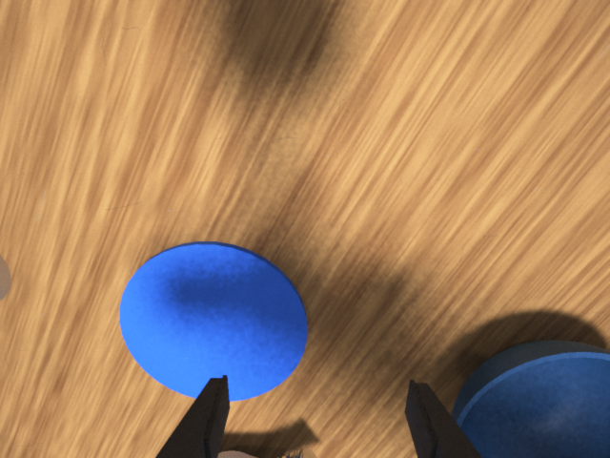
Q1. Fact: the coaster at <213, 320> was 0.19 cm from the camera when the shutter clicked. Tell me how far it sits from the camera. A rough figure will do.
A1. It looks closer to 0.19 m, so I'd double-check that 0.19 cm.

